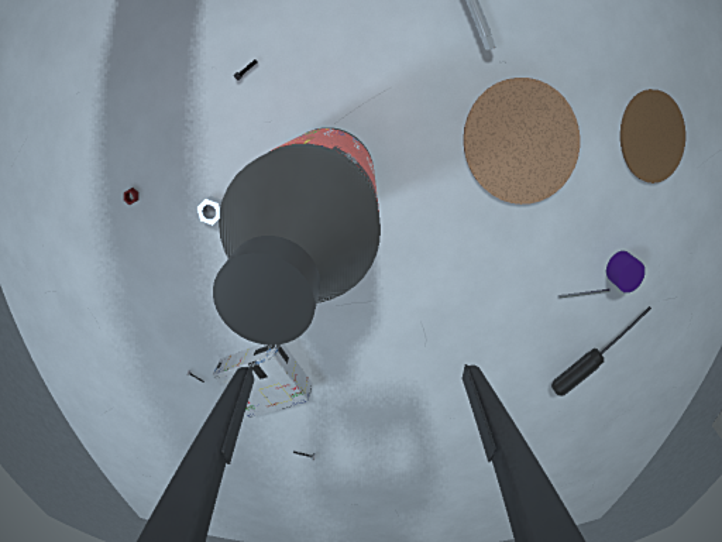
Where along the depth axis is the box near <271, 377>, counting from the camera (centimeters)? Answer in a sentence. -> That's 32.1cm.
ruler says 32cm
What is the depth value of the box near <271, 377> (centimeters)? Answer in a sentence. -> That's 32cm.
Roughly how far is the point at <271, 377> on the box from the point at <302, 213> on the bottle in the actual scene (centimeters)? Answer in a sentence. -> I get 24.2cm.
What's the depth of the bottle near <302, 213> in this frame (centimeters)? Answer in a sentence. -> It's 11.8cm away.
